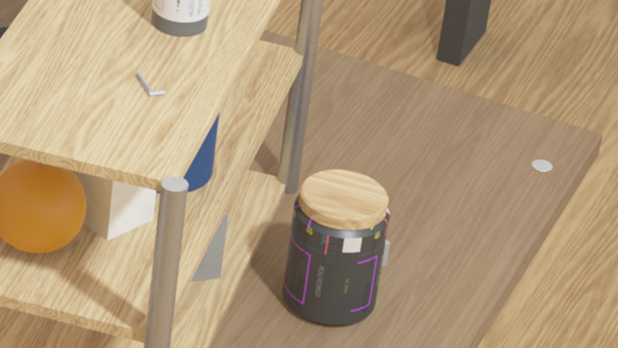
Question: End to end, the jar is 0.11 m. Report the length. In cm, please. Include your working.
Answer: Physical size ~ 11.0 cm, as given
So the length is 11.0 cm.
